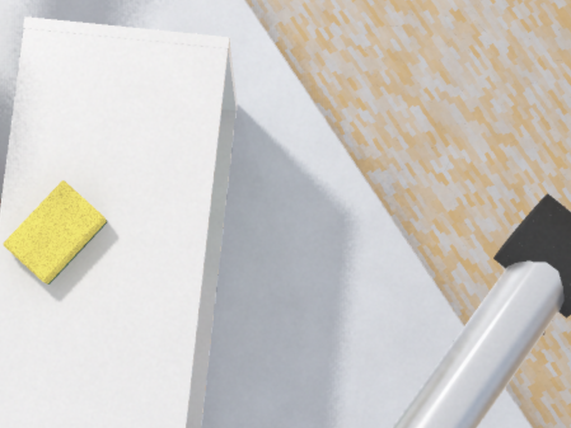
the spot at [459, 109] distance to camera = 2.37 m.
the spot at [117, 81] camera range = 1.31 m.
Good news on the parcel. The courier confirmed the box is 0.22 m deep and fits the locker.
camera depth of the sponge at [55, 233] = 1.26 m.
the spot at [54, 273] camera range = 1.26 m.
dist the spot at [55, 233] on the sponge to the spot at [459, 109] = 1.25 m.
